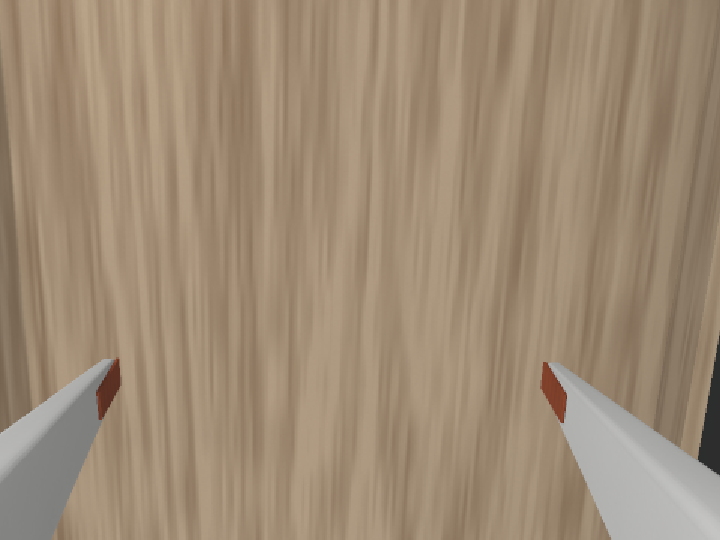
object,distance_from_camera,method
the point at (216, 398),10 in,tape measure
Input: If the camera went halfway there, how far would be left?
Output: 5 in
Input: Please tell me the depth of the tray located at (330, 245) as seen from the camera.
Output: 9.5 in
